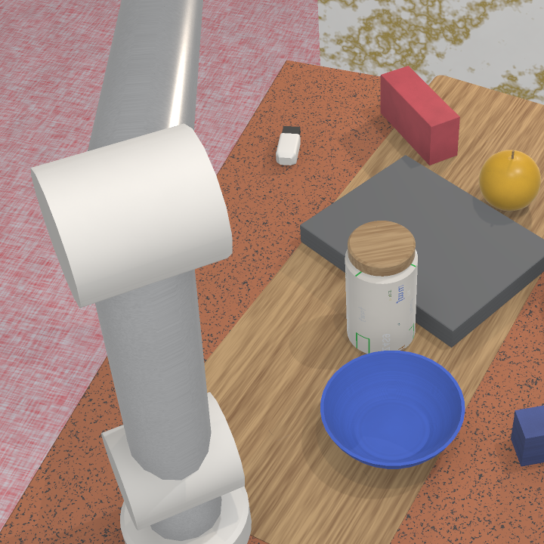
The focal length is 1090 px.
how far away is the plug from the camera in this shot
~1267mm
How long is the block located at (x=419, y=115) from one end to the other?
~132mm
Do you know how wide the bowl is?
~130mm
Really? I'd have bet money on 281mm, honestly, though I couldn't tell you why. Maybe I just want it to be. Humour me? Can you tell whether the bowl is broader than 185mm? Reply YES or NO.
NO
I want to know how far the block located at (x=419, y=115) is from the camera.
~1247mm
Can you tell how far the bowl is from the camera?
~1017mm
